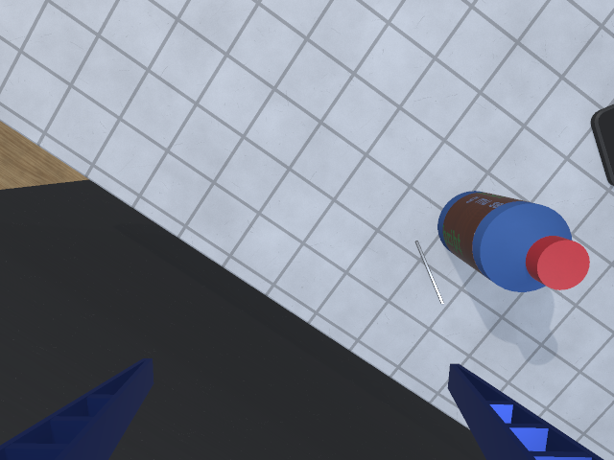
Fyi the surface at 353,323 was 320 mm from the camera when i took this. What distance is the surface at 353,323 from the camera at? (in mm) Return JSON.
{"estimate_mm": 320}

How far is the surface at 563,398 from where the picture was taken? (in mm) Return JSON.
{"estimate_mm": 330}

